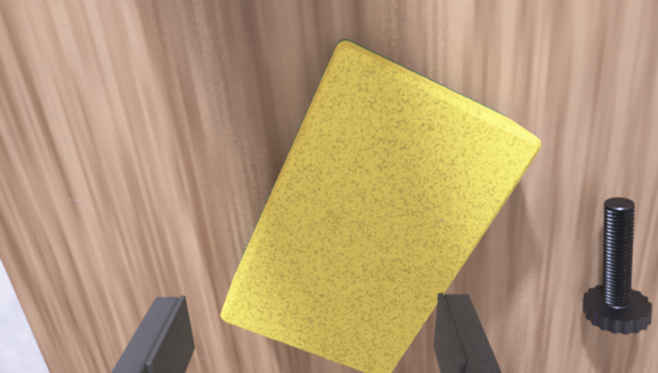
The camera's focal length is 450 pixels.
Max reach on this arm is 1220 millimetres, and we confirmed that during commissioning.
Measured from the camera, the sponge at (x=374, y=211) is 147 millimetres away.
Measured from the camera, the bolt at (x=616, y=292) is 178 millimetres away.
